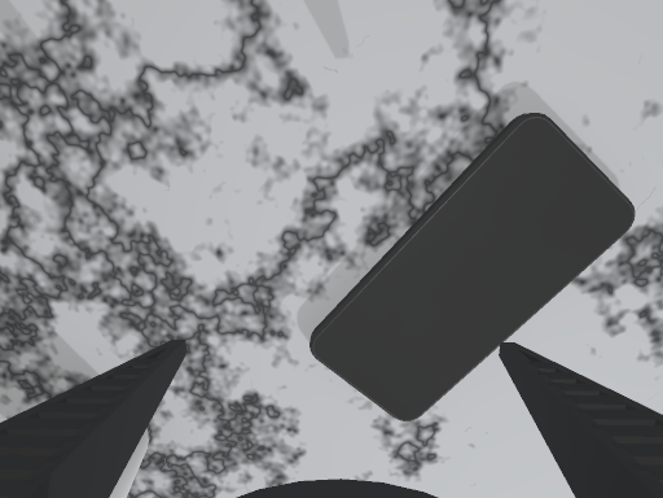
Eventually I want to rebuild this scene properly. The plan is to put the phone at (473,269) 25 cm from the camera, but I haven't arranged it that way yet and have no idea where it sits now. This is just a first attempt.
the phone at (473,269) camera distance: 17.5 cm
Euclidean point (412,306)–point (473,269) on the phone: 3.1 cm
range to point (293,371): 20.1 cm
